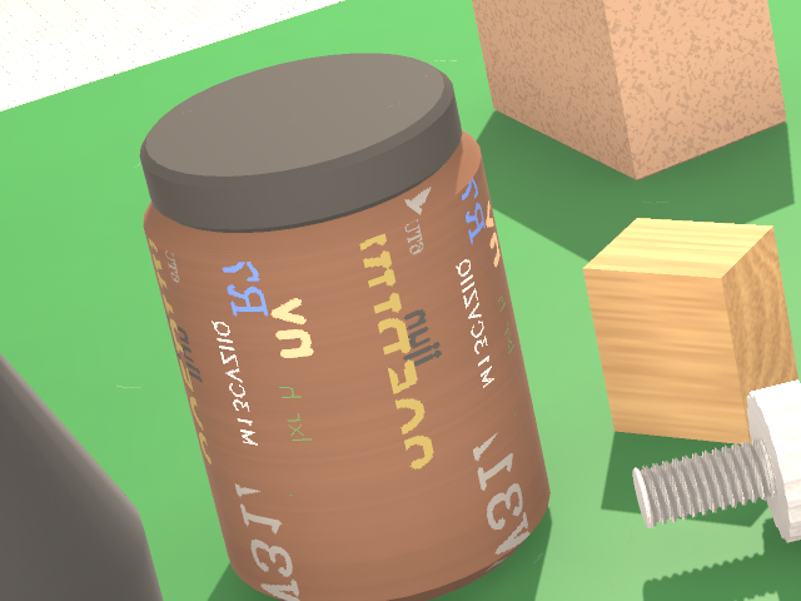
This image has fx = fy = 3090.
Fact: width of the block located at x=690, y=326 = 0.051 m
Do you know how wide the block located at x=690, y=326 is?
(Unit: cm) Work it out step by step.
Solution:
True size ≈ 5.1 cm (given)
No estimate is needed, so the answer is 5.1 cm.
